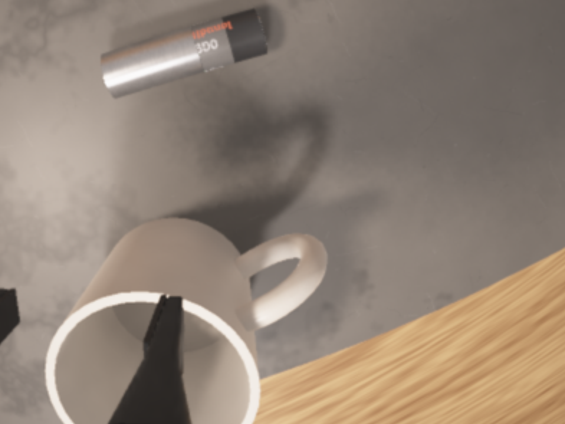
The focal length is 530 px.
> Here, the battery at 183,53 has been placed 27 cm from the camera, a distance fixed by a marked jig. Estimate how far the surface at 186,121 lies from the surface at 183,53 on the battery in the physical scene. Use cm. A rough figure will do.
about 5 cm
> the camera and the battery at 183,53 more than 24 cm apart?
yep
